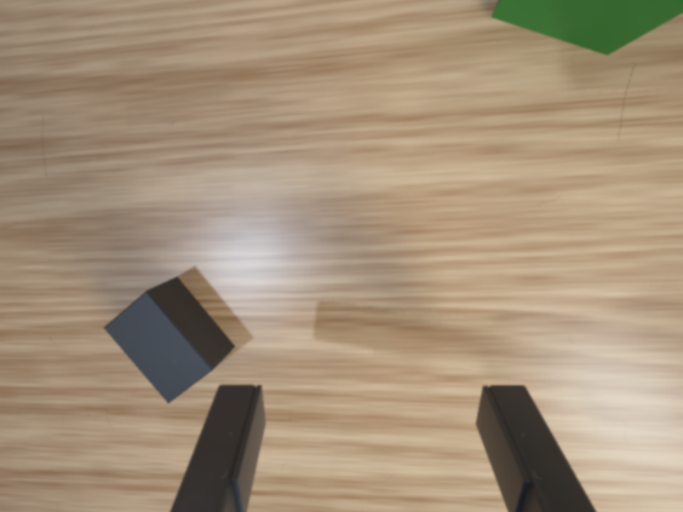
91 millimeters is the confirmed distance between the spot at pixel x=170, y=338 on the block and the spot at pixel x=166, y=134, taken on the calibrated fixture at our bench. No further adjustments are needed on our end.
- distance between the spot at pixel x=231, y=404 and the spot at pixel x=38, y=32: 188 millimeters
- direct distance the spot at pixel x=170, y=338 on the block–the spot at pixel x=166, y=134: 91 millimeters
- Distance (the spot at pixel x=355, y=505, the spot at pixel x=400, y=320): 102 millimeters
